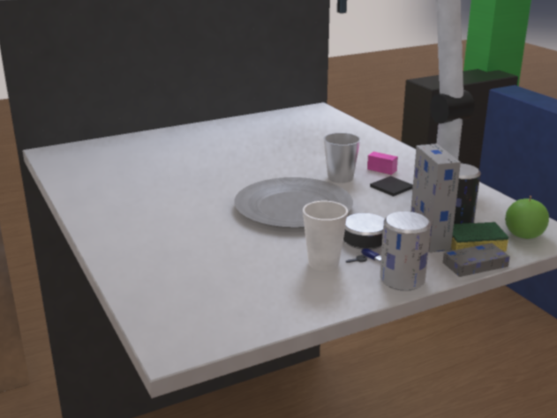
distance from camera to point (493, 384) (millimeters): 2342
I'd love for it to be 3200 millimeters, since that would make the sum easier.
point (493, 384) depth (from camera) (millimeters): 2342
